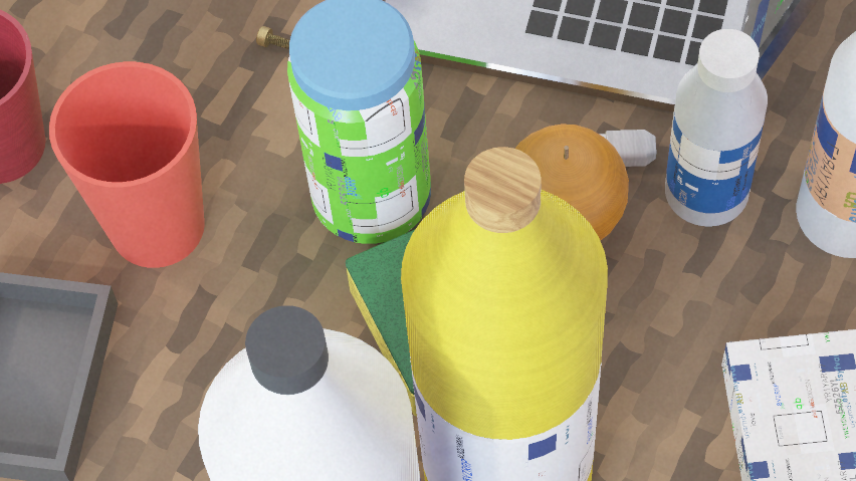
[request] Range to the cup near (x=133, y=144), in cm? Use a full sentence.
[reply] Seen from the camera, the cup near (x=133, y=144) lies at a depth of 110.6 centimetres.
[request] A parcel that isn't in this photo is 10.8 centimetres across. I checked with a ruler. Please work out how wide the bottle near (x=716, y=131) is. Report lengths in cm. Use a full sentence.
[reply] The physical width of the bottle near (x=716, y=131) comes out to 4.6 centimetres.
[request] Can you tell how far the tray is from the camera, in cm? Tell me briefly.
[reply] The depth of the tray is 109.1 centimetres.
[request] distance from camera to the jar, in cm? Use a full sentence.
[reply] The distance between the lens and the jar is 100.6 centimetres.
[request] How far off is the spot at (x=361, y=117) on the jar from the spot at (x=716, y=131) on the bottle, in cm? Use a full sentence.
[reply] The straight-line distance between the spot at (x=716, y=131) on the bottle and the spot at (x=361, y=117) on the jar is 18.5 centimetres.
